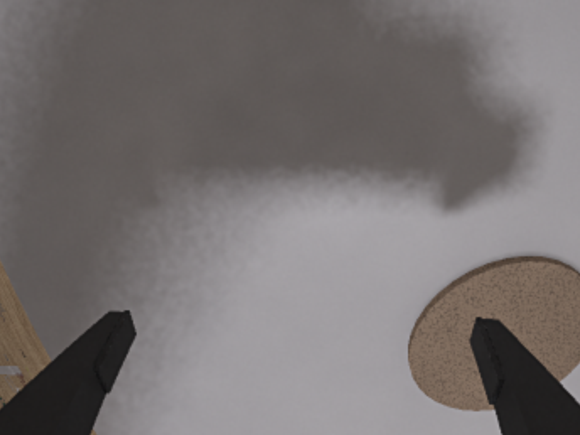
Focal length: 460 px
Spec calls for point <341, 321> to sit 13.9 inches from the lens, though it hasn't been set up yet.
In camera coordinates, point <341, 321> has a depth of 7.1 inches.
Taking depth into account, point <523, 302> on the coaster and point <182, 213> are 5.3 inches apart.
